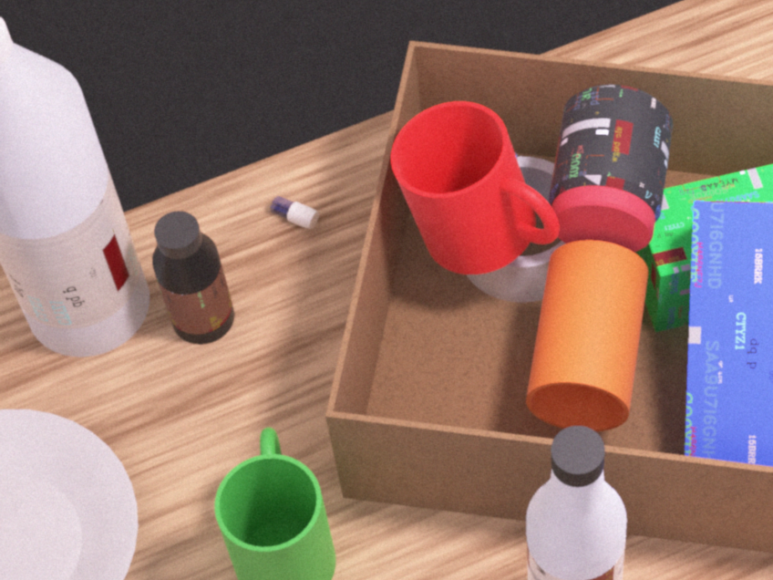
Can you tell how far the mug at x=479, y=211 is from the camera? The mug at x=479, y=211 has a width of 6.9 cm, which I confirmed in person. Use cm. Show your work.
Physical size = 6.9 cm (as stated)
Opposite edges: (413, 215), (516, 161)
Apparent size = sqrt((516 - 413)^2 + (215 - 161)^2) = 116 px
Focal length: about 1970 px
Distance from the camera = focal length * physical size / apparent size = 1970 * 6.9 / 116 = 117.2 cm
